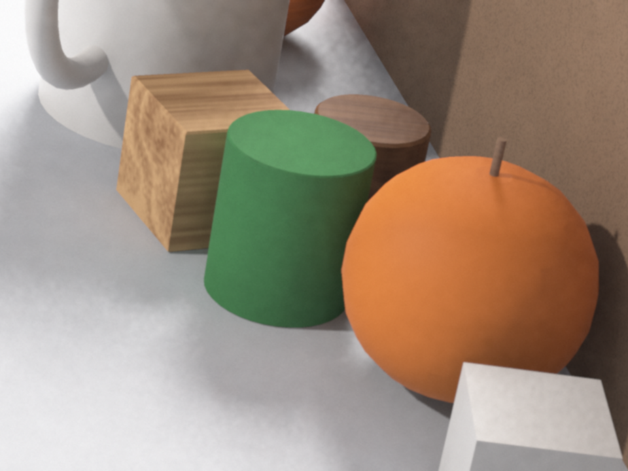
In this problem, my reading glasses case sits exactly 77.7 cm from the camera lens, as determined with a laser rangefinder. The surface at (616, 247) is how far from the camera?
54.6 cm
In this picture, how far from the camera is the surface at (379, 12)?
75.6 cm
